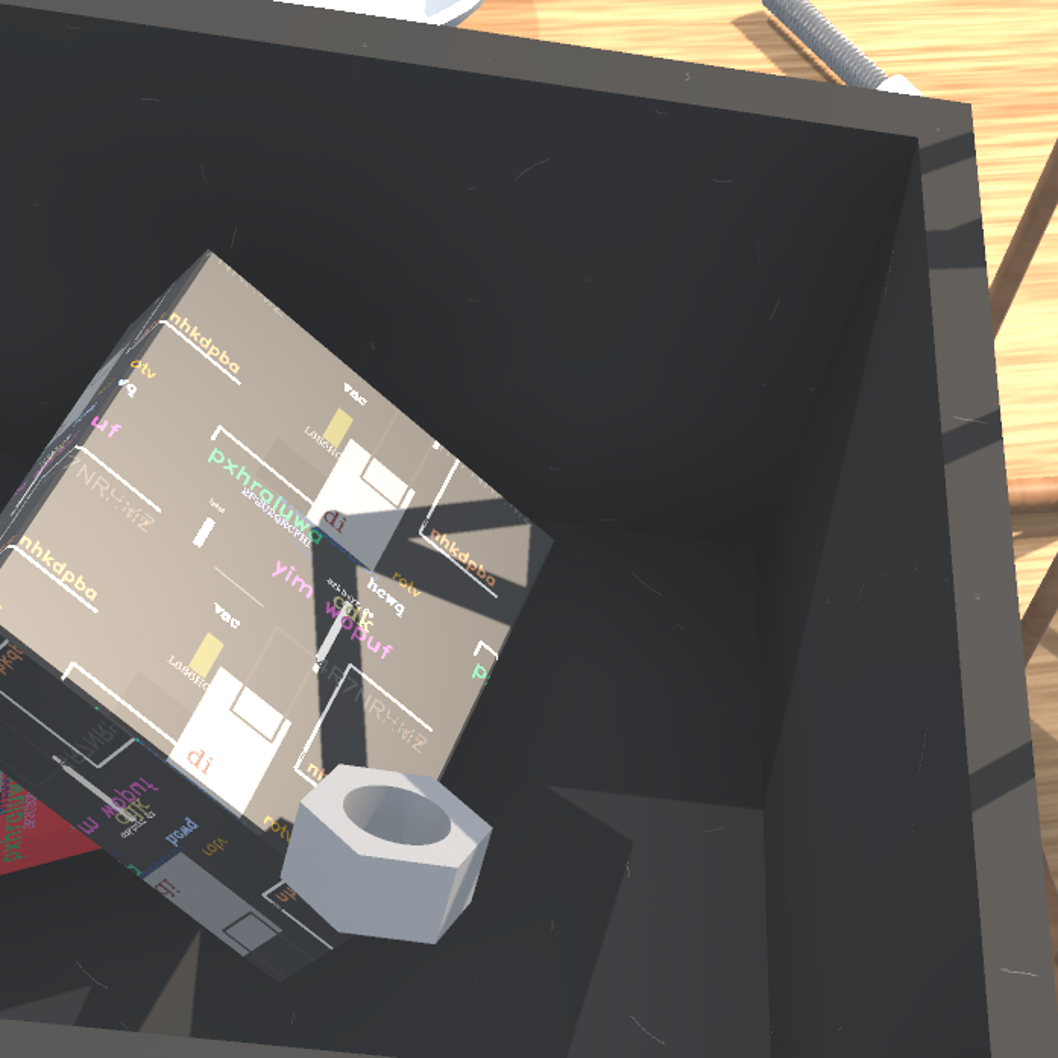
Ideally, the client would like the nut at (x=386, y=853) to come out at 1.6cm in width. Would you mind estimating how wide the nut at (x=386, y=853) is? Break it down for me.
Depth ~ 44.0 cm
Opposite edges: (294, 830), (477, 878)
Size in the image = sqrt((477 - 294)**2 + (878 - 830)**2) = 189 px
Focal length ~ 2980 px
Actual size = depth * size in the image / focal length = 44.0 * 189 / 2980 = 2.8 cm
